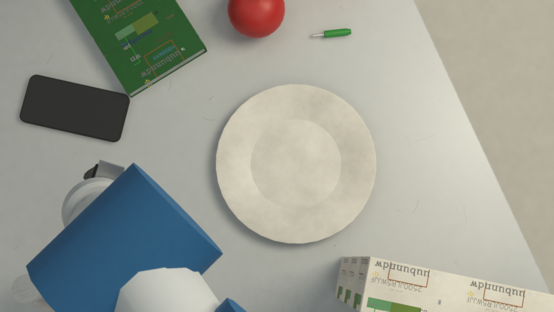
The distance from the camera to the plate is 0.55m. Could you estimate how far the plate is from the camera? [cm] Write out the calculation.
Depth ≈ 55.0 cm (as stated)
There's nothing to calculate: the depth is 55.0 cm.
